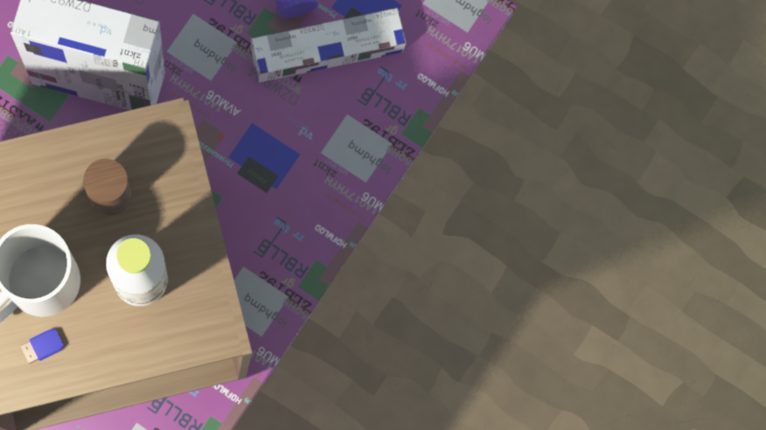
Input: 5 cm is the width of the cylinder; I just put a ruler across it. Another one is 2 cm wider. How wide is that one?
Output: It works out to 7 cm.
